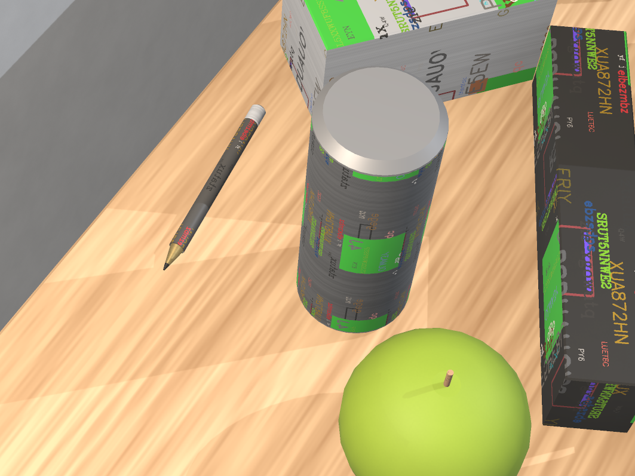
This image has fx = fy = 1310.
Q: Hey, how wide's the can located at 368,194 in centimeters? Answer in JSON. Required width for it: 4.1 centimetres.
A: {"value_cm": 5.2}
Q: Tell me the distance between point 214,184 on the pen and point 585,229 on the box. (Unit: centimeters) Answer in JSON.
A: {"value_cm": 17.7}
